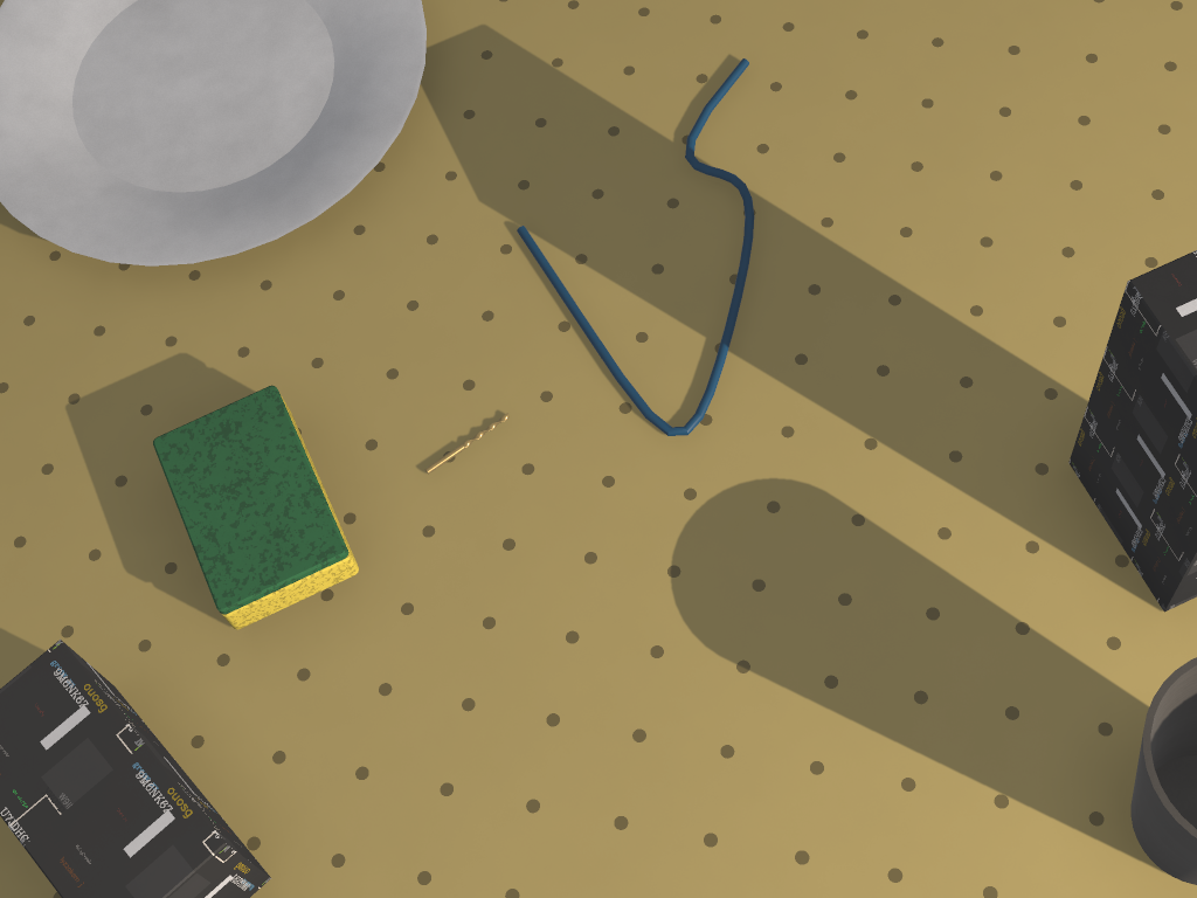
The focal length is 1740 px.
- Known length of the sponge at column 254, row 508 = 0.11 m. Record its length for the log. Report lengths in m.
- The longest visible dimension of the sponge at column 254, row 508 is 0.11 m.
